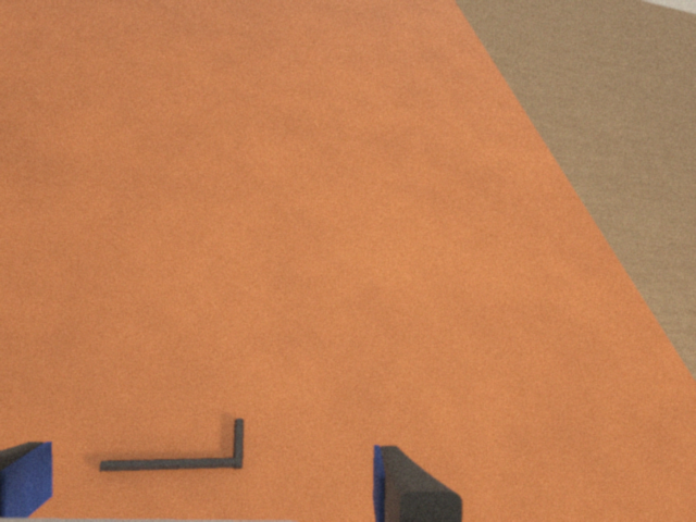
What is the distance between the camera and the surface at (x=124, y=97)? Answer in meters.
about 0.412 metres
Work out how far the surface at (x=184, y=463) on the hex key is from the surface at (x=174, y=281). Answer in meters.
about 0.113 metres
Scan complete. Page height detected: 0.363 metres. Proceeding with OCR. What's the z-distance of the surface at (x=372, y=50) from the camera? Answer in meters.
about 0.587 metres
